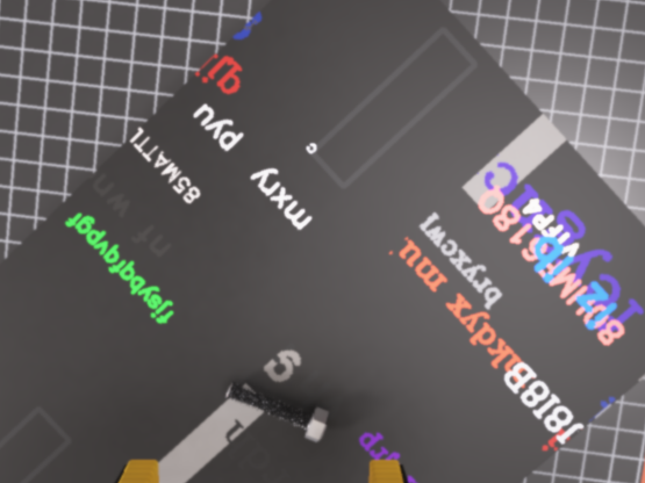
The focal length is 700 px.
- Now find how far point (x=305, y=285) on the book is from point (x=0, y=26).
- 145 mm
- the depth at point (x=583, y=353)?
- 224 mm
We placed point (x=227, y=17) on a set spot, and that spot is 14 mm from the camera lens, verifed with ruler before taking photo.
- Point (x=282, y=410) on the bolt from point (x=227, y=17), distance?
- 136 mm
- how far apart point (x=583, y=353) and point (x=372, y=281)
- 71 mm
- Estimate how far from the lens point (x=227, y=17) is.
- I think there's been a mix-up: it looks like 248 mm, not 14 mm.
